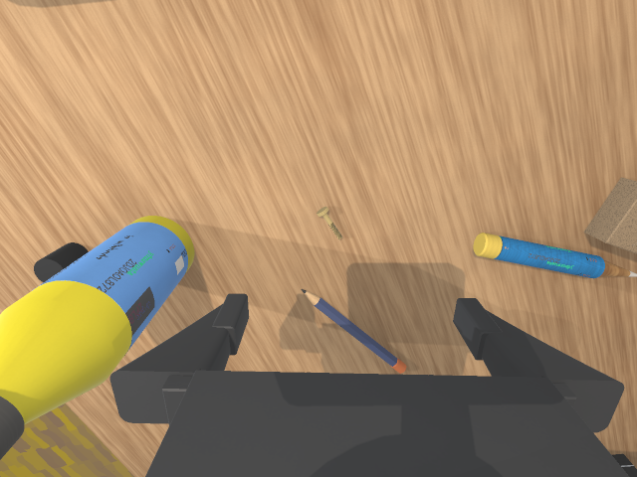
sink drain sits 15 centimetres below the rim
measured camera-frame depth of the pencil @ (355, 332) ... 30 centimetres
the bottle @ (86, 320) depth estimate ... 16 centimetres
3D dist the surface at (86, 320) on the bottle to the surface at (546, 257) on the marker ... 30 centimetres
